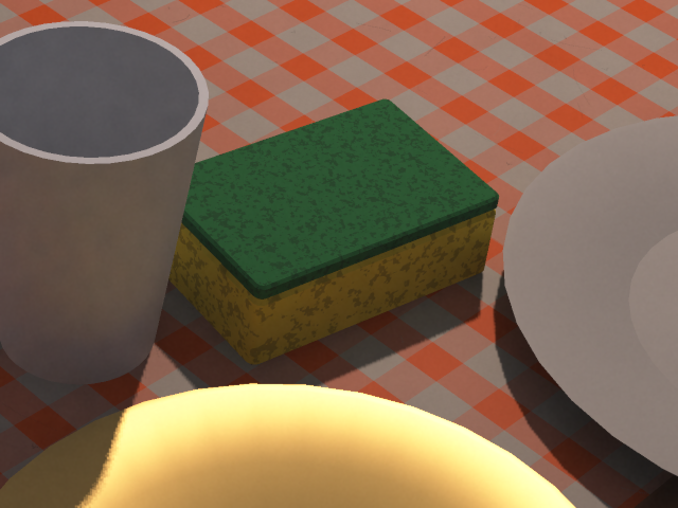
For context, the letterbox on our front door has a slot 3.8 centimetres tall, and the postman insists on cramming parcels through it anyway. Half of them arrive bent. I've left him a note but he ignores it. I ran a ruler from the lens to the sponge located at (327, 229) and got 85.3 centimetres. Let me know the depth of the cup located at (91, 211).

75.6 centimetres

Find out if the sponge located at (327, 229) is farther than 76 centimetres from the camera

Yes

